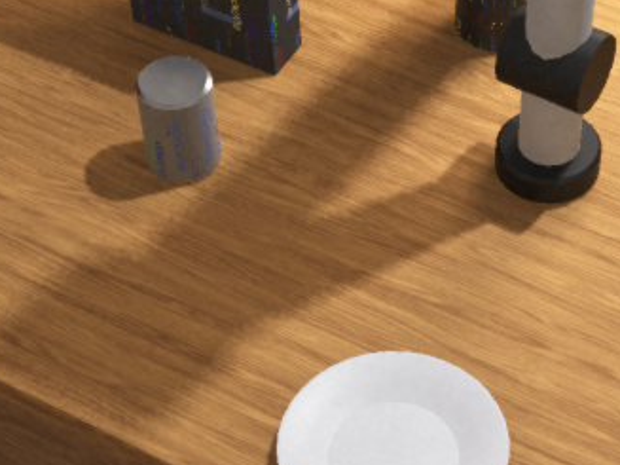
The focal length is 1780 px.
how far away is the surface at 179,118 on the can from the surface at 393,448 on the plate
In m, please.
0.39
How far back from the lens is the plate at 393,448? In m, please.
1.56
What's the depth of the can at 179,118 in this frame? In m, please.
1.71
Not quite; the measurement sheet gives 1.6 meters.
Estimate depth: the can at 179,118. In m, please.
1.6
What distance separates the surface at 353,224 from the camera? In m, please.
1.62
